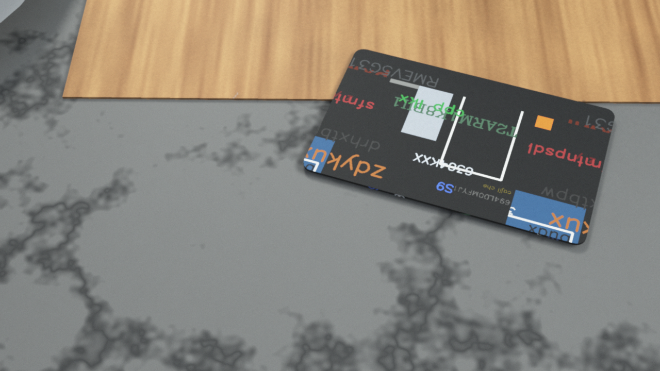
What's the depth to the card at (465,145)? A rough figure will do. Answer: 29cm.
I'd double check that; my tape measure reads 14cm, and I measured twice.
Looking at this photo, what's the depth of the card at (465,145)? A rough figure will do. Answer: 14cm.
